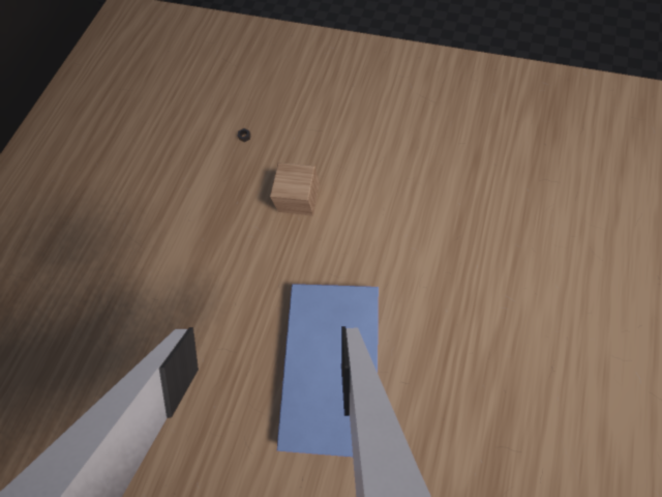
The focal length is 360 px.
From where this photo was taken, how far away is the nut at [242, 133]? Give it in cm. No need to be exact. 41
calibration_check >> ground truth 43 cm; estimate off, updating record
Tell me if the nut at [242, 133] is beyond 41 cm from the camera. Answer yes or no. yes
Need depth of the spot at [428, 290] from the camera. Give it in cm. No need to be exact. 35
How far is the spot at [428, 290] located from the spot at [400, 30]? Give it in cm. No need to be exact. 166
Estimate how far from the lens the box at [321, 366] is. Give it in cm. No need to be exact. 31
